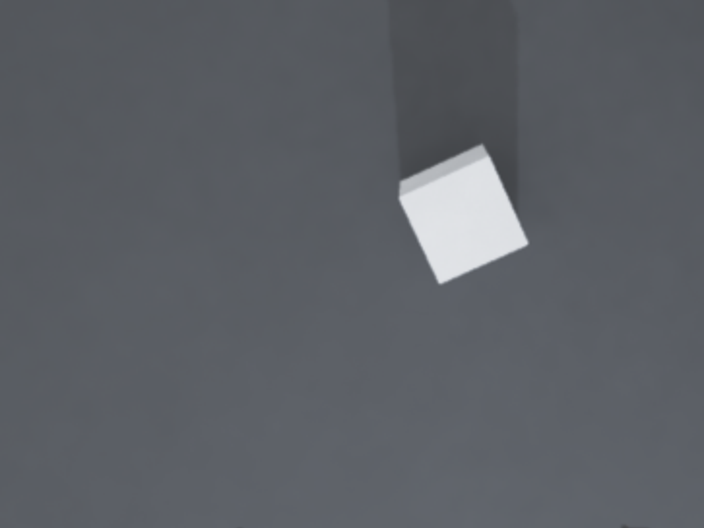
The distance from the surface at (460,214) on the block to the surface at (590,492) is 145 millimeters.
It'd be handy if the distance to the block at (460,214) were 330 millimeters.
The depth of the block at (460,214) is 344 millimeters.
